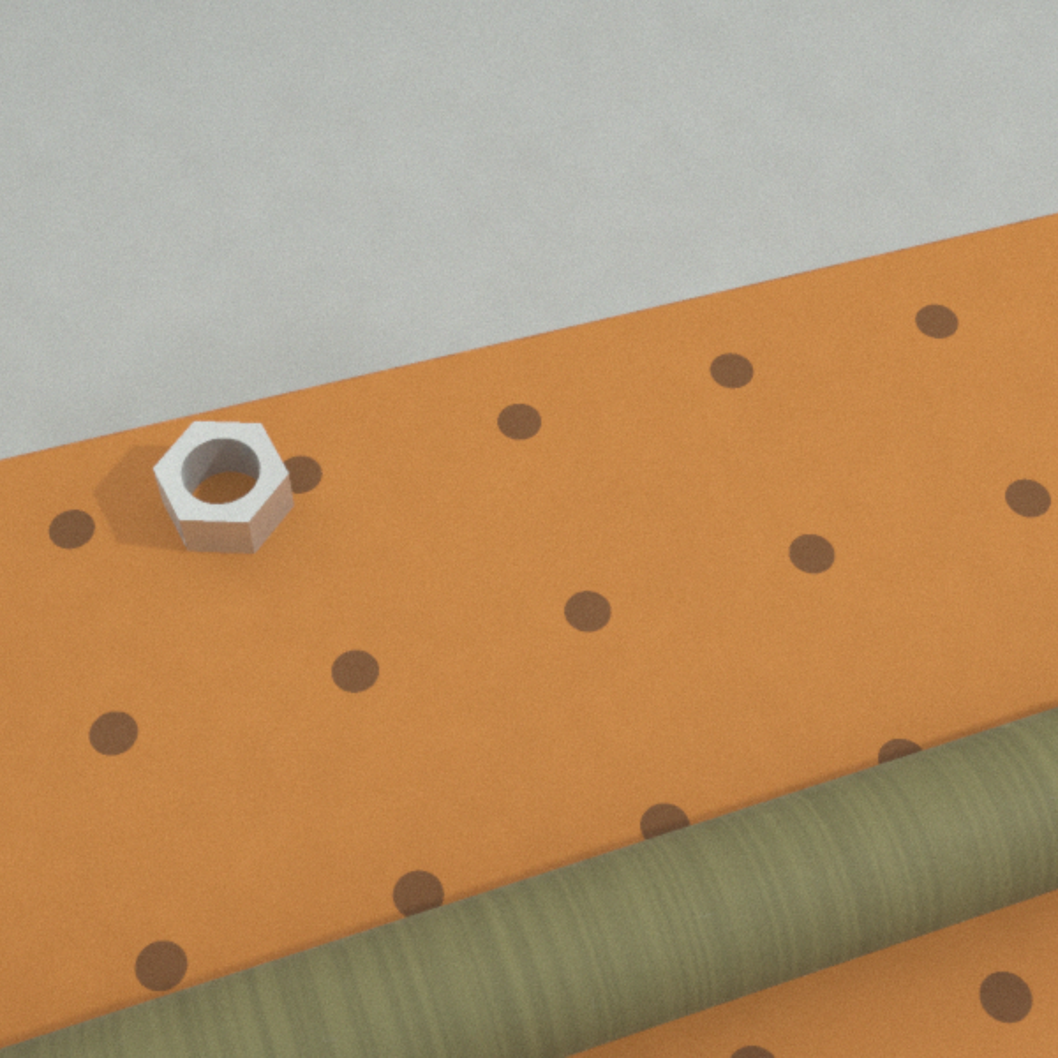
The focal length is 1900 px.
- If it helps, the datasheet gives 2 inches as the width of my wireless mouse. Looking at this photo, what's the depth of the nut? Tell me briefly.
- That's 12.5 inches.
